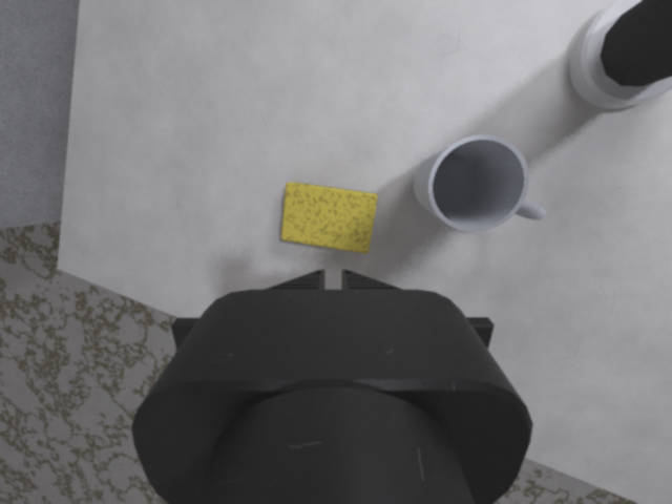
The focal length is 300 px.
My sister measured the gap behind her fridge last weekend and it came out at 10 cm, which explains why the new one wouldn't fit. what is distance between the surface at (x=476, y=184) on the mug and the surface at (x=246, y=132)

25.4 cm

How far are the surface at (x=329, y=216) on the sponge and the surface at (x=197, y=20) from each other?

25 cm

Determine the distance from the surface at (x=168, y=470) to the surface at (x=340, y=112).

32.1 cm

